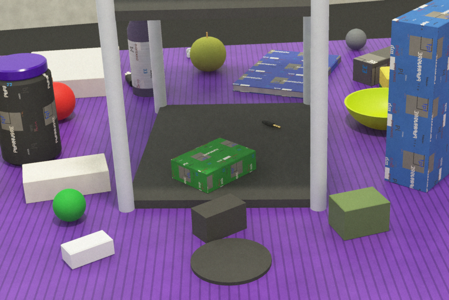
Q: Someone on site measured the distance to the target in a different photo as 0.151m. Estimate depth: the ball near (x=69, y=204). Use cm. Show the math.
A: Real span: about 3.9 cm
Endpoints: (52, 205), (85, 205)
Span in the image = 85 - 52 = 33 px
Focal length: about 800 px
Distance = focal length * real span / span in the image = 800 * 3.9 / 33 = 94.5 cm
